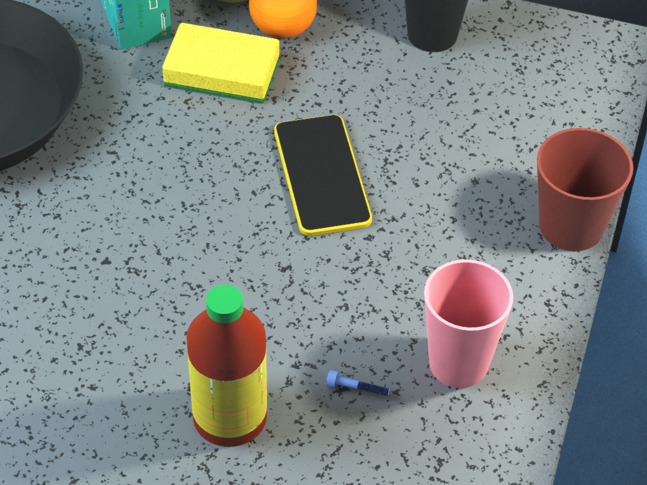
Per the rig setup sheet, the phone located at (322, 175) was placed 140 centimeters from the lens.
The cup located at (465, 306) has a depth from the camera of 127 centimeters.
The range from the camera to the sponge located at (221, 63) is 146 centimeters.
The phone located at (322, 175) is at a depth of 140 centimeters.
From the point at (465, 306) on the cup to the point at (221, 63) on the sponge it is 34 centimeters.
